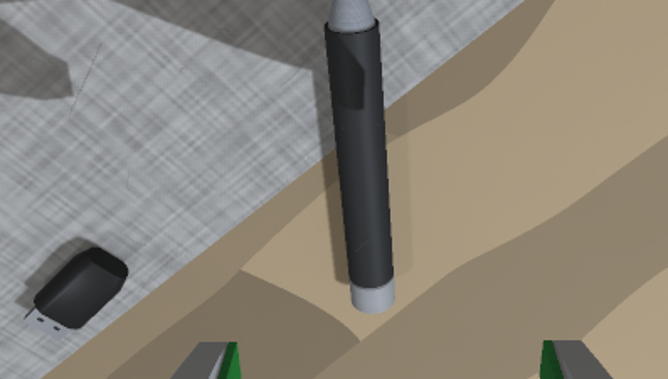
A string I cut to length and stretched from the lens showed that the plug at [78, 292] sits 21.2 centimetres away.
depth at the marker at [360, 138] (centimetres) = 18.4
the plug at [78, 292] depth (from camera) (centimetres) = 21.2
